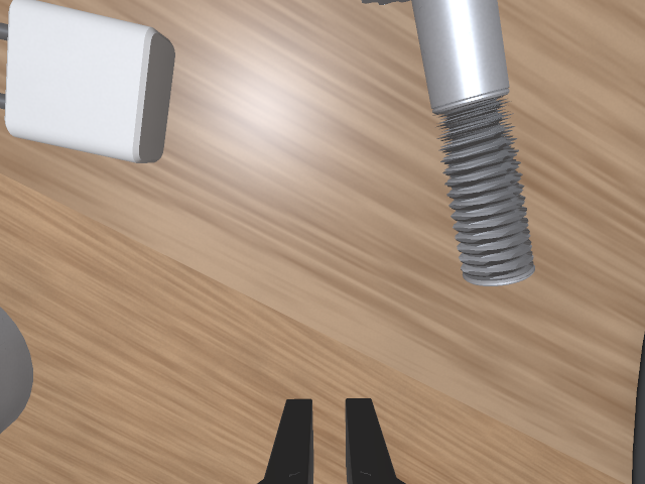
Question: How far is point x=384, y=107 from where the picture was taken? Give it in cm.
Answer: 13 cm

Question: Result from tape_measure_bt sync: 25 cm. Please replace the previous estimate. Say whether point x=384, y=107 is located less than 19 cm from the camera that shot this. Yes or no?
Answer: no

